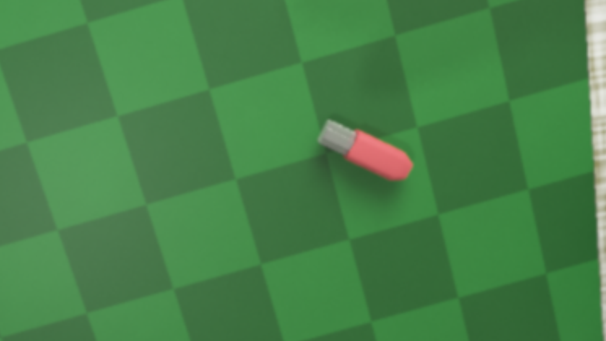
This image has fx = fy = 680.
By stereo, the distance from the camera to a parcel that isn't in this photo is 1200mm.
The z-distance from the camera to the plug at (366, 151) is 334mm.
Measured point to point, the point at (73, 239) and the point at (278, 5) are 156mm apart.
